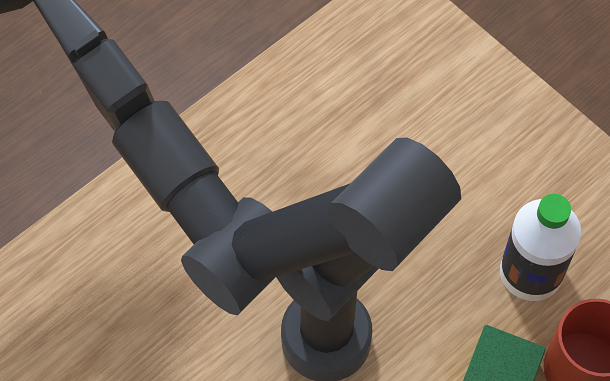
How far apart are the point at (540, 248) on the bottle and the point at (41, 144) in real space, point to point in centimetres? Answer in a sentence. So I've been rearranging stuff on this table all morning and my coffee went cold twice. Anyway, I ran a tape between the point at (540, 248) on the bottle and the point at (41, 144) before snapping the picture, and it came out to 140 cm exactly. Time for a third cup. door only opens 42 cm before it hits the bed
Taking depth into account, the point at (540, 248) on the bottle and the point at (41, 144) are 140 cm apart.
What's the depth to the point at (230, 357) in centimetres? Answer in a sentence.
Measured from the camera, the point at (230, 357) is 156 cm away.
